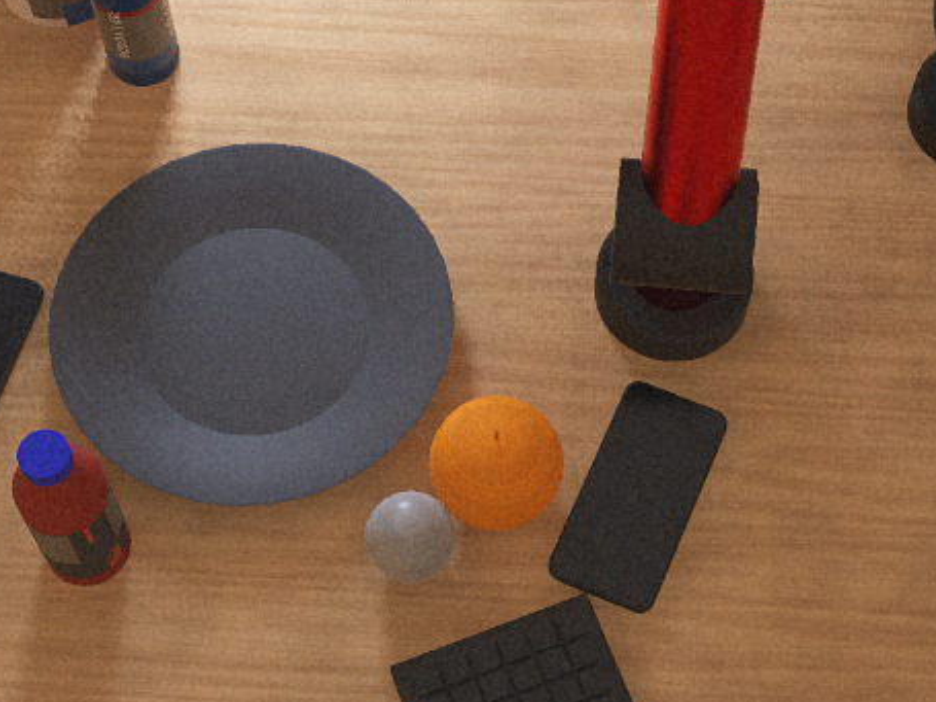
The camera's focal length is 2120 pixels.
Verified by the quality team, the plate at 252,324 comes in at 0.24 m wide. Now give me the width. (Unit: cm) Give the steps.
Actual span = 24.0 cm (given)
So the width is 24.0 cm.
